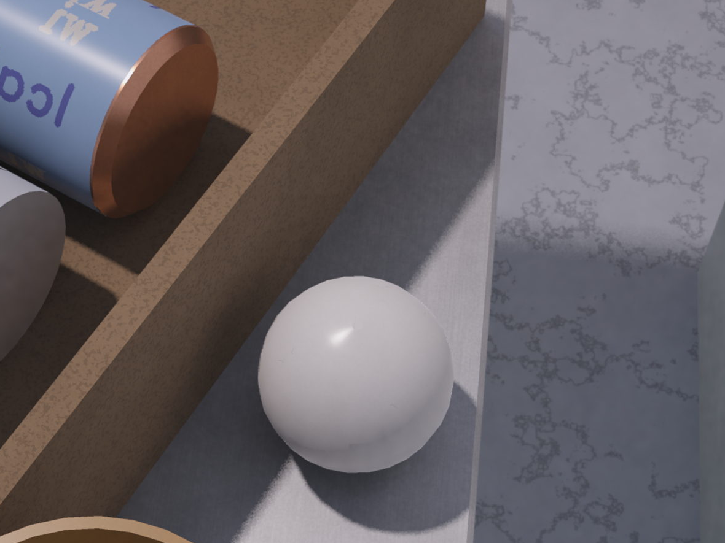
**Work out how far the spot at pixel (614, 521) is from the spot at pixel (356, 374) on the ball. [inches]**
39 inches

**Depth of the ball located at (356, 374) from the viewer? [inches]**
16.4 inches

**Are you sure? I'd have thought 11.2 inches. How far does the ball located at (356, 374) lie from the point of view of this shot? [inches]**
16.4 inches

